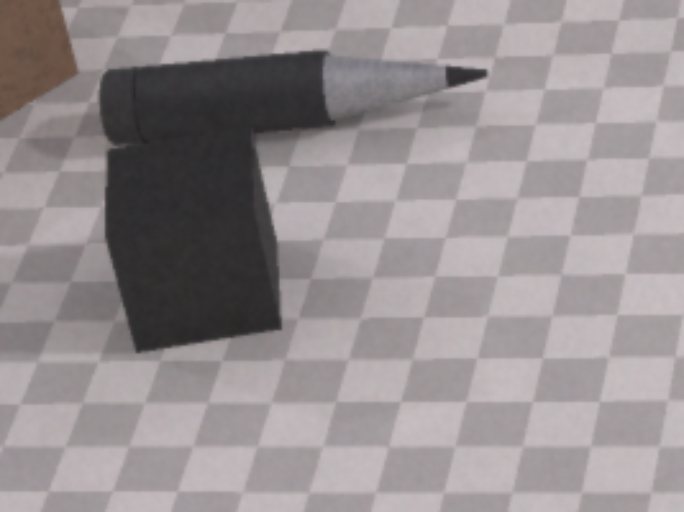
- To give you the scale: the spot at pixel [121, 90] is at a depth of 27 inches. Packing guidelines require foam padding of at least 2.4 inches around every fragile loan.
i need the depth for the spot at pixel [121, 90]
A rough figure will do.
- From what you told me, 27 inches.
